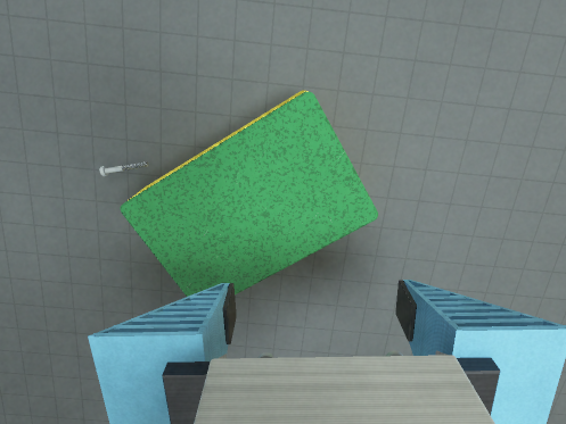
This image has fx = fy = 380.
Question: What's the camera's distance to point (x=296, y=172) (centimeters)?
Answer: 17.6 cm

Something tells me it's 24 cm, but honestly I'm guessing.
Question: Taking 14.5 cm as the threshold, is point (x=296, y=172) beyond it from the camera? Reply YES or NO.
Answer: YES

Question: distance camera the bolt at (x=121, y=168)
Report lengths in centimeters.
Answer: 20.5 cm

